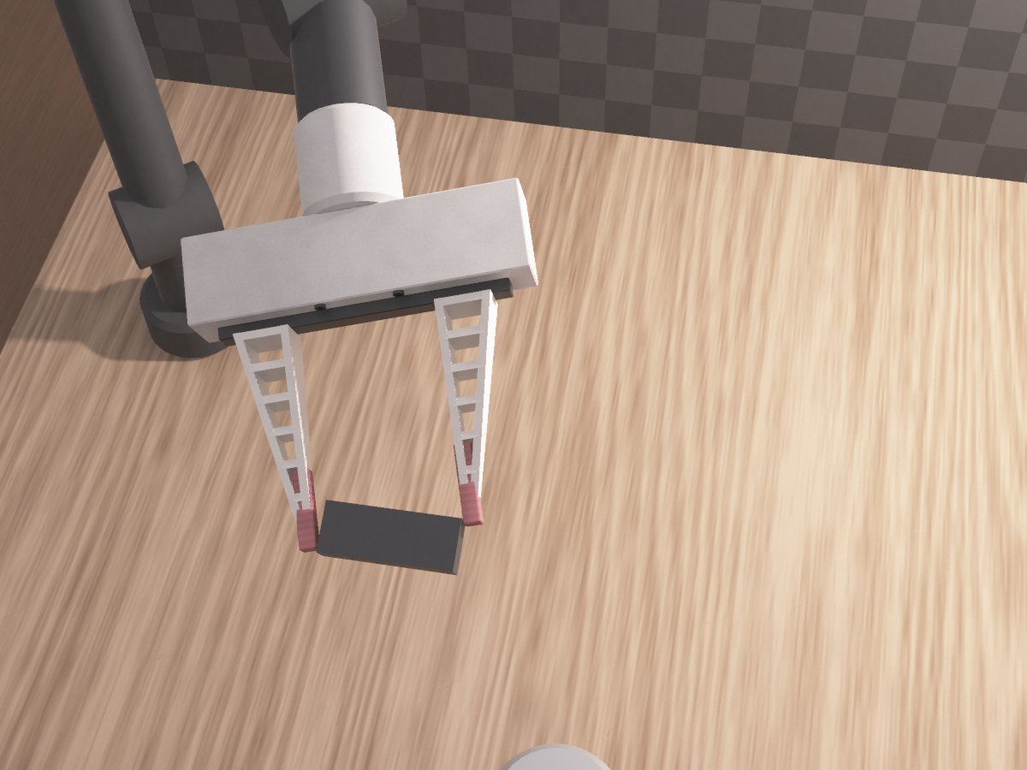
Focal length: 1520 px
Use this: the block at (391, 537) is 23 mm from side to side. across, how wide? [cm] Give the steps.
Real size = 2.3 cm (as stated)
So the width is 2.3 cm.
